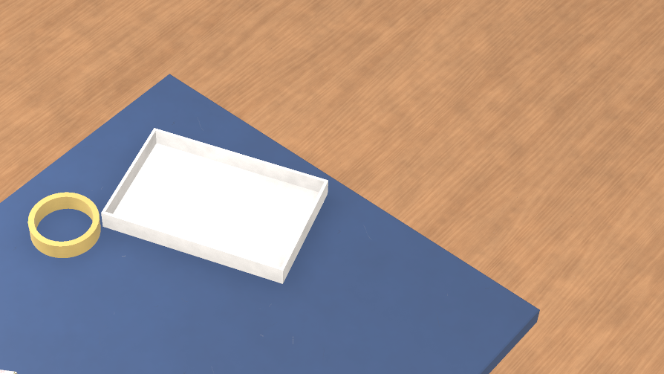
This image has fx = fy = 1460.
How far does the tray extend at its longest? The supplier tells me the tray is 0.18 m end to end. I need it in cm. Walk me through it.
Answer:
Actual span = 18.0 cm (from the question)
Answer: 18.0 cm
